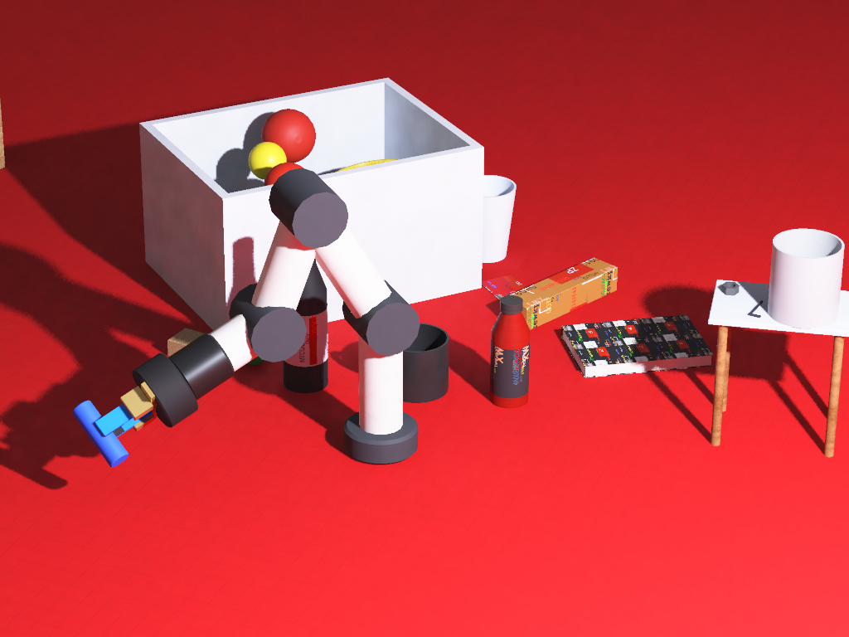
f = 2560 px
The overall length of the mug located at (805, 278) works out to 0.13 m.
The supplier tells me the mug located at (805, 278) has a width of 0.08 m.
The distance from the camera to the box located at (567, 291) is 3.34 m.
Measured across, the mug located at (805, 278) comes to 0.08 m.
